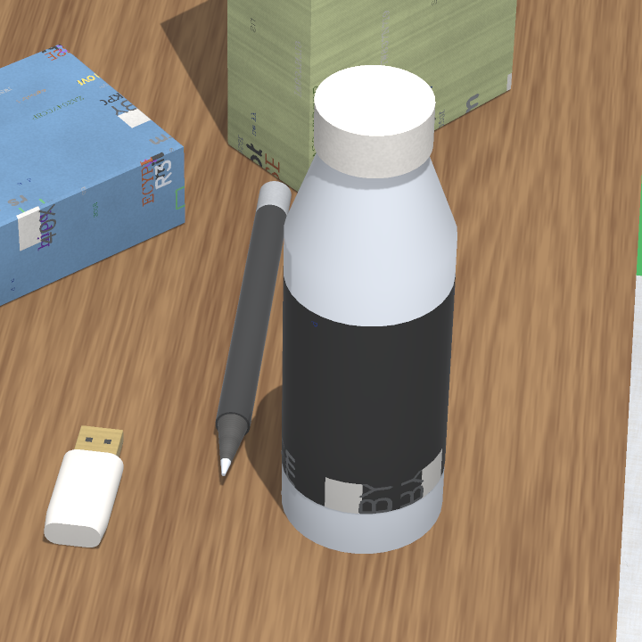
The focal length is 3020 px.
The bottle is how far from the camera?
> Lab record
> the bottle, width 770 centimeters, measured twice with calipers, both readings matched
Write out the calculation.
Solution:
770 centimeters can't be right, so I'll go by the picture.
Actual span ≈ 4.4 cm
Edge pixels: (283, 307), (453, 310)
Span in the image = √((453 − 283)² + (310 − 307)²) = 170 px
Distance = focal length × actual span ÷ span in the image = 3020 × 4.4 ÷ 170 = 78.2 cm
